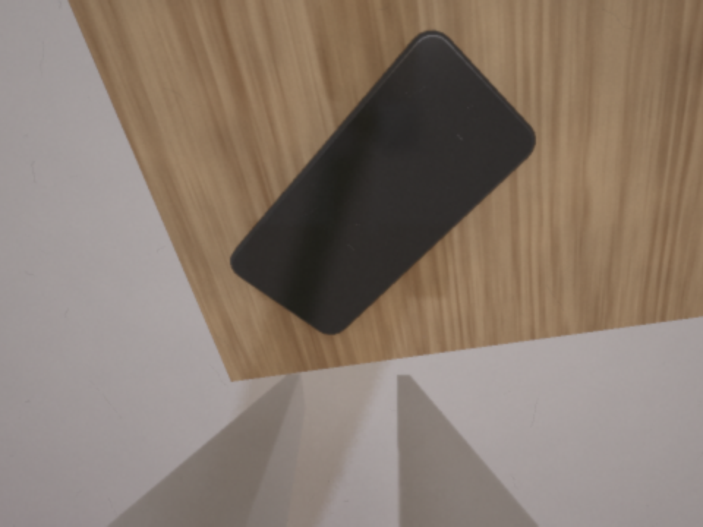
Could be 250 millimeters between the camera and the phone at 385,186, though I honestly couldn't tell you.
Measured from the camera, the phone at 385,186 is 204 millimeters away.
